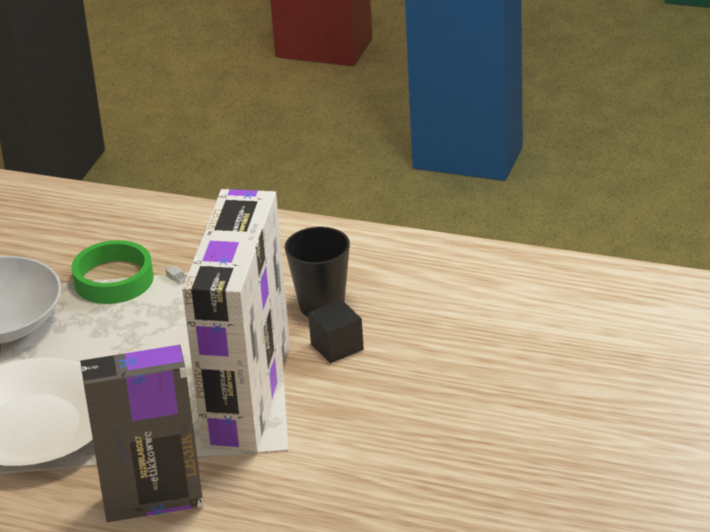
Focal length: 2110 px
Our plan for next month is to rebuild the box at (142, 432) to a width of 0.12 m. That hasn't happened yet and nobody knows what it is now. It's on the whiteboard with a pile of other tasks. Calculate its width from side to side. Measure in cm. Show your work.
Depth ~ 201.1 cm
Edges: (92, 441), (192, 425)
Apparent size = sqrt((192 - 92)**2 + (441 - 425)**2) = 101 px
Physical size = depth * apparent size / focal length = 201.1 * 101 / 2110 = 9.6 cm
